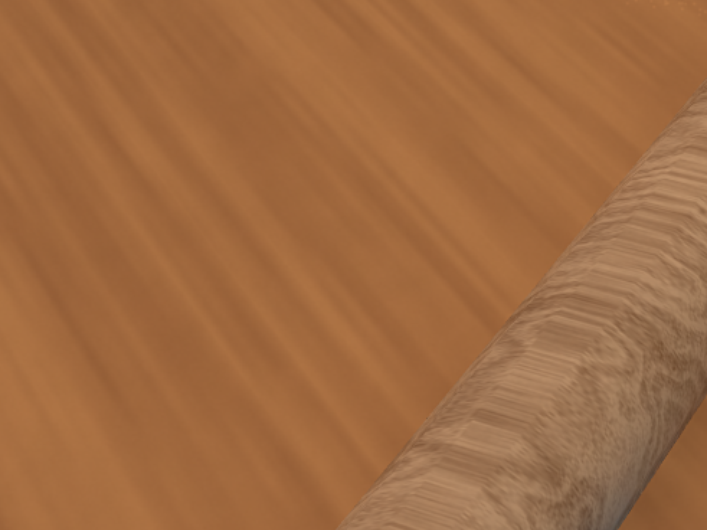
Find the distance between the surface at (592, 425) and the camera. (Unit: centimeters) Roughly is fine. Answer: 26 cm
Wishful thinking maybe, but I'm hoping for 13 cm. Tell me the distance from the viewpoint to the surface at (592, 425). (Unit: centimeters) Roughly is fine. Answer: 26 cm
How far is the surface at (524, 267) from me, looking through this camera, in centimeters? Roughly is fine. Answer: 34 cm
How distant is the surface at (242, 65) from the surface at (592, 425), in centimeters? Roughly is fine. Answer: 14 cm
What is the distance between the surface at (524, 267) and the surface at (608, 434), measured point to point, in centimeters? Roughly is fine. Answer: 7 cm
